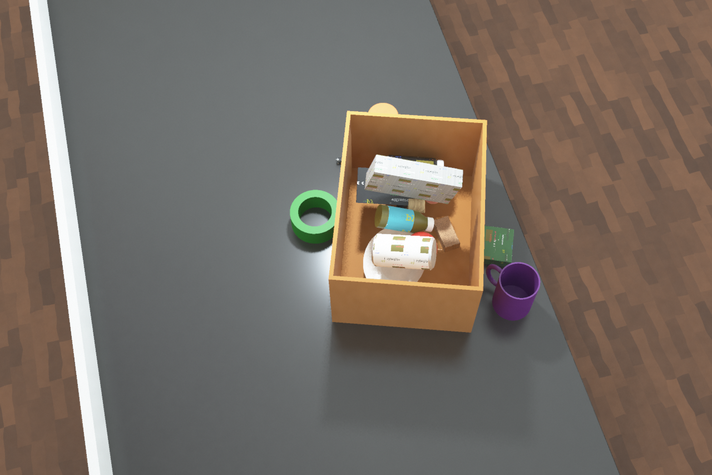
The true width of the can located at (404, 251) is 0.06 m.
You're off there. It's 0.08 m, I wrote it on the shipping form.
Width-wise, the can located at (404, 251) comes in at 0.08 m.
